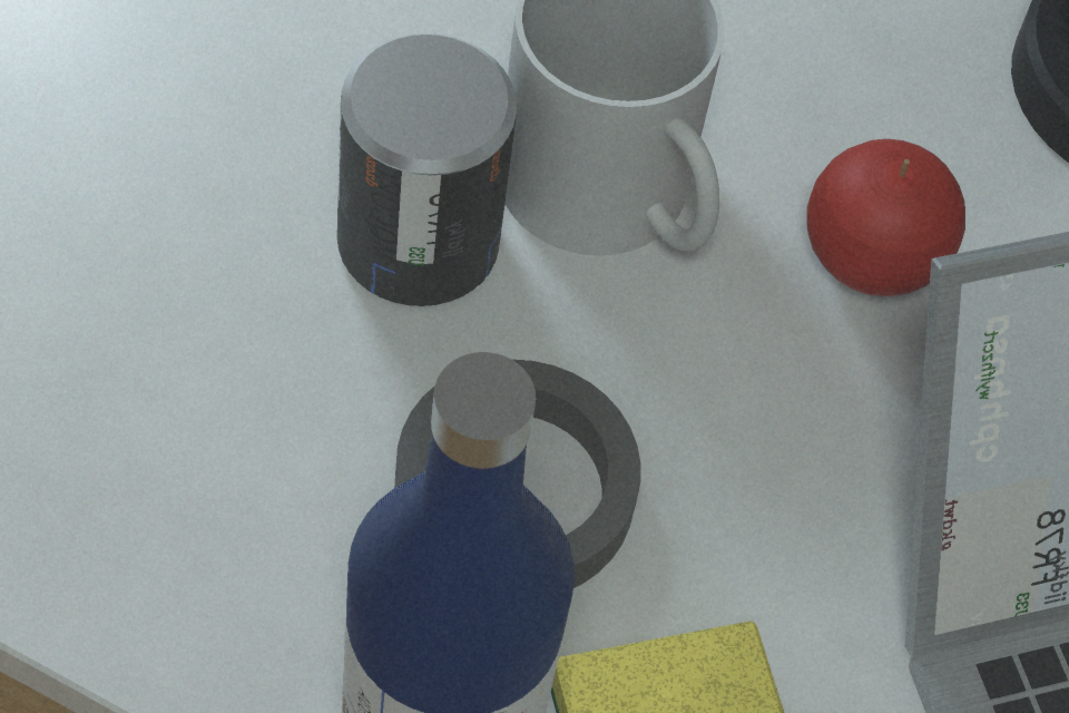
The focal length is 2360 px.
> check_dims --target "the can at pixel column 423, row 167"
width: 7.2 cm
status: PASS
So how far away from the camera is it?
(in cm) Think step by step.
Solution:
Physical size = 7.2 cm (your figure)
Edge pixels: (338, 168), (507, 172)
Size in pixels = sqrt((507 - 338)**2 + (172 - 168)**2) = 169 px
Distance = focal length * physical size / size in pixels = 2360 * 7.2 / 169 = 100.5 cm
